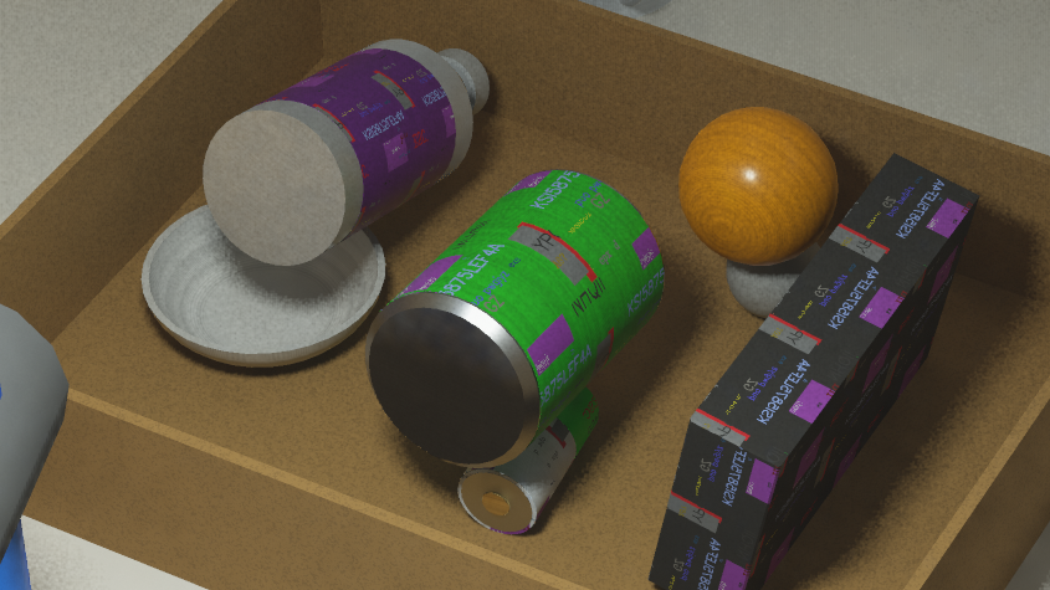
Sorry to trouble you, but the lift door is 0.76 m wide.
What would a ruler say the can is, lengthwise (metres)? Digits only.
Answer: 0.13
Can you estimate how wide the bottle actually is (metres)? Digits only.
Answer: 0.06
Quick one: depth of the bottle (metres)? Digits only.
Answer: 1.56
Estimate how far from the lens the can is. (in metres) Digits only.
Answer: 1.49
